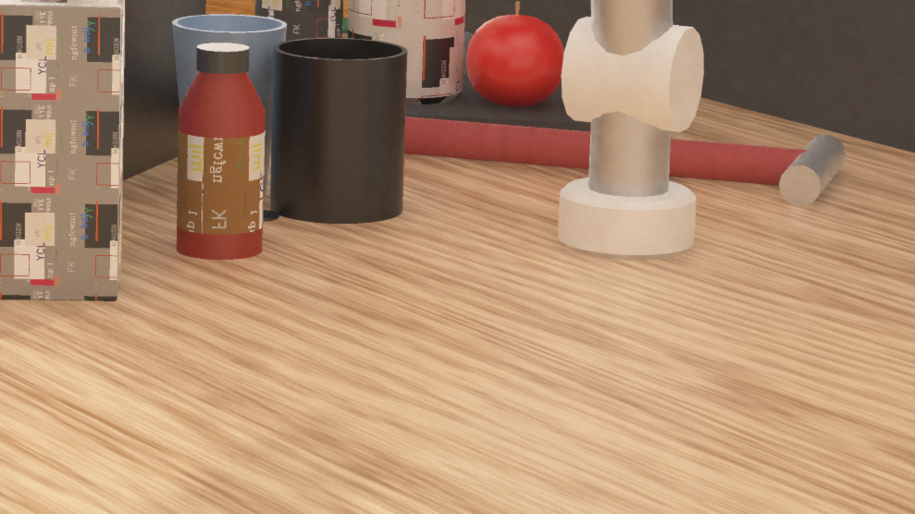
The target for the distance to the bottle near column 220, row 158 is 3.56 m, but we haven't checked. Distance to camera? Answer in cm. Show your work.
True size ≈ 4.9 cm
Edge pixels: (177, 150), (263, 151)
Apparent size = √((263 − 177)² + (151 − 150)²) = 86 px
Focal length ≈ 3130 px
Depth = focal length × true size ÷ apparent size = 3130 × 4.9 ÷ 86 = 178.3 cm
